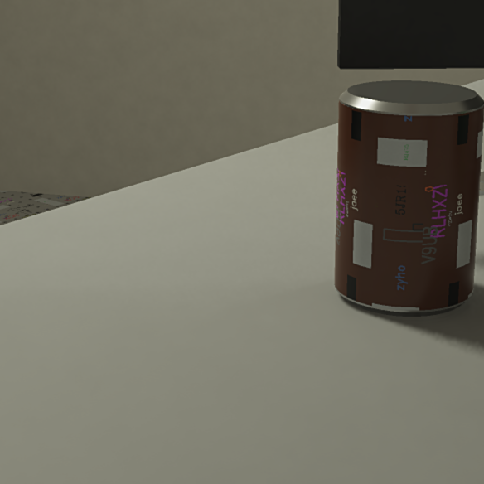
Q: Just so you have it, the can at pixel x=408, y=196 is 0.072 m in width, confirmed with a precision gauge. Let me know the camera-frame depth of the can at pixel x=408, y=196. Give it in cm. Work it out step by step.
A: Real size: about 7.2 cm (from the question)
Edge pixels: (336, 194), (478, 202)
Size in the image = sqrt((478 - 336)^2 + (202 - 194)^2) = 142 px
Focal length: about 1070 px
Depth = focal length * real size / size in the image = 1070 * 7.2 / 142 = 54.3 cm
